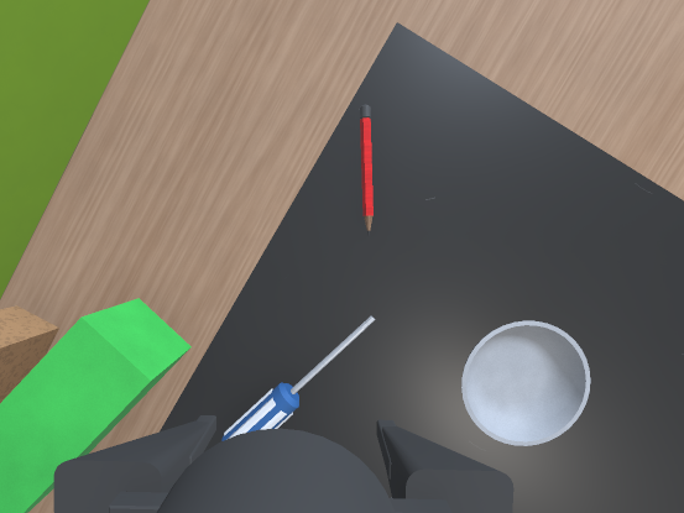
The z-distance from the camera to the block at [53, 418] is 17 cm.
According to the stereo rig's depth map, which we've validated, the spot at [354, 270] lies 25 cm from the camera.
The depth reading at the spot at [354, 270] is 25 cm.
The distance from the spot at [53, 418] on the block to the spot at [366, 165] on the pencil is 26 cm.
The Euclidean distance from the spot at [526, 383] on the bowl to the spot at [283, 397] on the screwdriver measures 18 cm.
